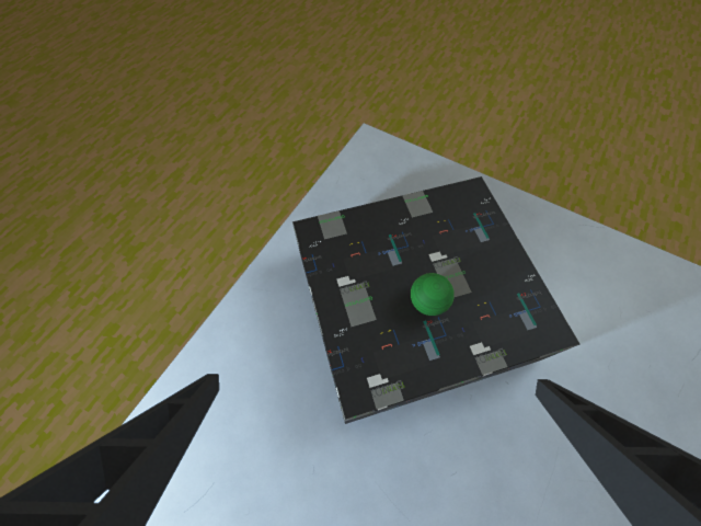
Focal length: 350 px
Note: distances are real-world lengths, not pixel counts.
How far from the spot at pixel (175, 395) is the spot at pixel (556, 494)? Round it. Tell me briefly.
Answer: I get 40 centimetres.
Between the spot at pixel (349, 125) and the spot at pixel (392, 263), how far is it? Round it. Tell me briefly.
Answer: 118 centimetres
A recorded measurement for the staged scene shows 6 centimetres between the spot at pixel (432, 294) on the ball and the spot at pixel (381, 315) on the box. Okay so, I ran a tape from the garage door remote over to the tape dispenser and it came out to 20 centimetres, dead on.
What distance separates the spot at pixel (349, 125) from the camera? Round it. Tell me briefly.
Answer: 149 centimetres.
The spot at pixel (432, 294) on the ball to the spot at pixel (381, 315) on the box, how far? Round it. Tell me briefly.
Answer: It's 6 centimetres, as stated.
